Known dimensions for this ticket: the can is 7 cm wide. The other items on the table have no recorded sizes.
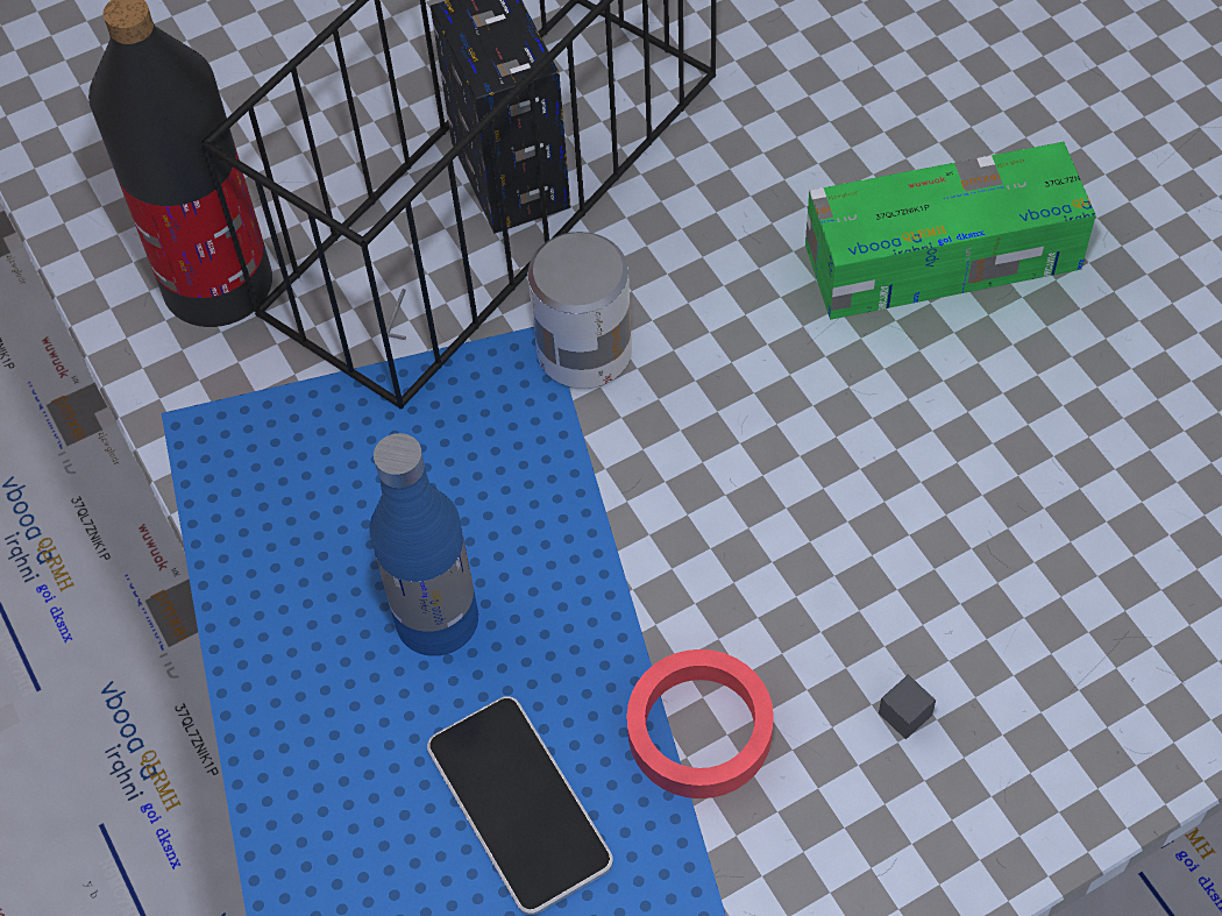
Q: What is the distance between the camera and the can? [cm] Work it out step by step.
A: True span ≈ 7.0 cm, as given
Endpoints: (532, 312), (629, 307)
Span in the image = sqrt((629 - 532)^2 + (312 - 307)^2) = 97 px
Focal length ≈ 2050 px
Depth = focal length * true span / span in the image = 2050 * 7.0 / 97 = 147.9 cm
